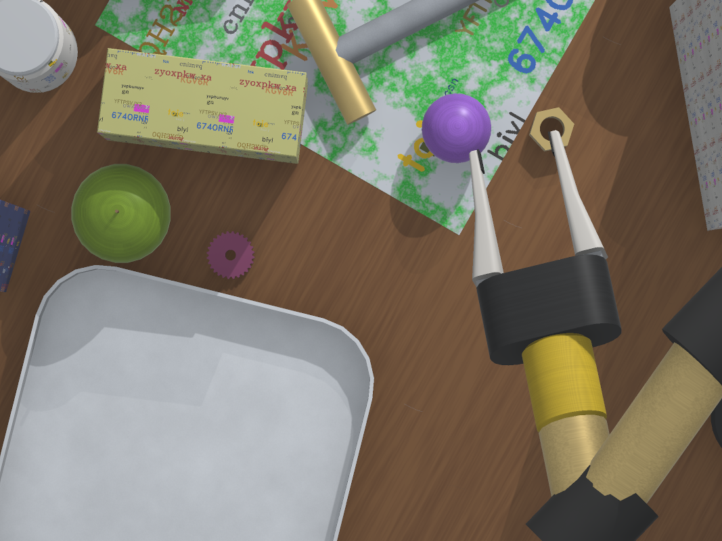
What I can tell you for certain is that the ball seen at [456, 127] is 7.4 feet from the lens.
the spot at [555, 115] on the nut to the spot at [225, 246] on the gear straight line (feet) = 0.9
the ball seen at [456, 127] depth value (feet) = 7.4
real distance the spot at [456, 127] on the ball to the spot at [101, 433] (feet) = 1.2
